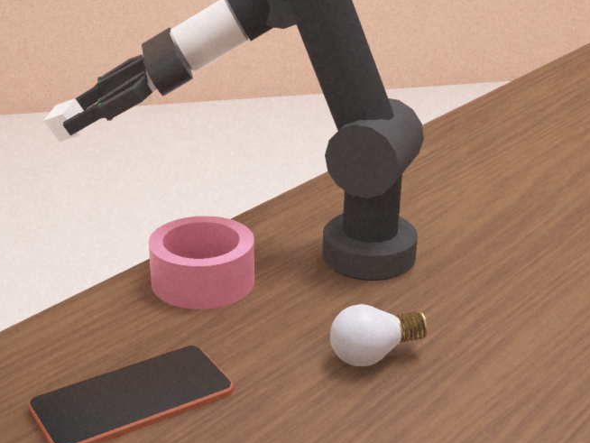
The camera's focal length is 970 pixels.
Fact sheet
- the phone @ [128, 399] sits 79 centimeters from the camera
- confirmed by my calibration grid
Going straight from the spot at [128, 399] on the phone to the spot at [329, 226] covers 31.4 centimeters.
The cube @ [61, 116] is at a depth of 108.5 centimeters.
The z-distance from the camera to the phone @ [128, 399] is 79 centimeters.
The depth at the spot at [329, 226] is 101 centimeters.
